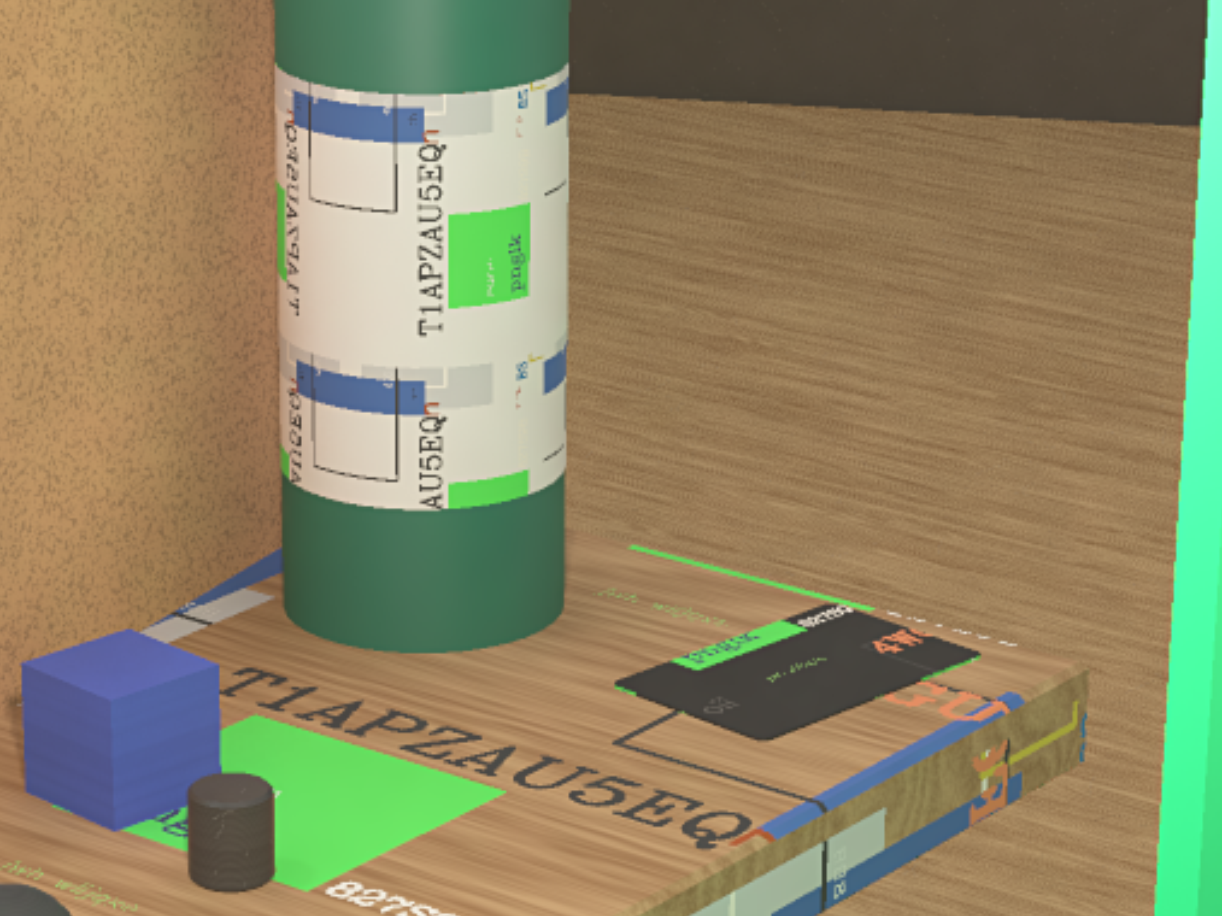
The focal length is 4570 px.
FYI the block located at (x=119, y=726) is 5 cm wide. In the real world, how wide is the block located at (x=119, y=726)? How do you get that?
Real size ≈ 5.0 cm (given)
No estimate is needed, so the answer is 5.0 cm.
